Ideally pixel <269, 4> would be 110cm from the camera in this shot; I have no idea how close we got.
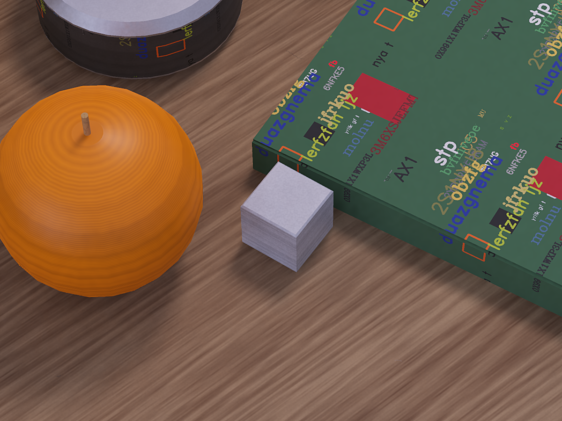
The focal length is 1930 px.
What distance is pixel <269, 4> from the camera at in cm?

80.3cm

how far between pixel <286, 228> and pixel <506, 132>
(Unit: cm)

9.7cm

